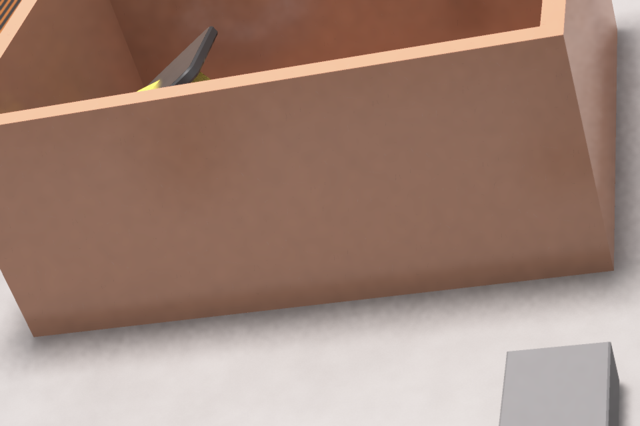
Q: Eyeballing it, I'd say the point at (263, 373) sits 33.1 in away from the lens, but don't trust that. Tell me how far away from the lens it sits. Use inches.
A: 37.8 in
